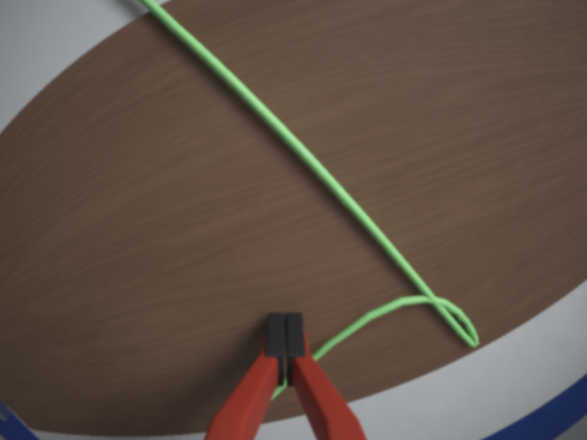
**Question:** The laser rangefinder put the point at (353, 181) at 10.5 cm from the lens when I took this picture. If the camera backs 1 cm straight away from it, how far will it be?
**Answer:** 11.5 cm

